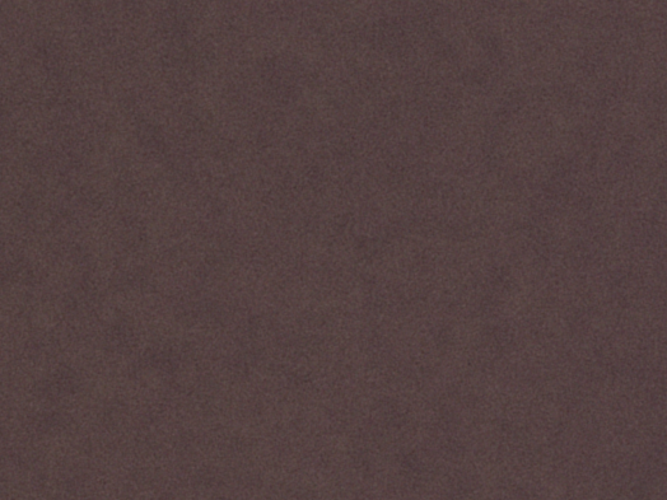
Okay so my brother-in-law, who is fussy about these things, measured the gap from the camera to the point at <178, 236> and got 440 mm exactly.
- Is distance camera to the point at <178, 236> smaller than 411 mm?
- No.
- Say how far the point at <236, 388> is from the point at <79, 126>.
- ~28 mm.
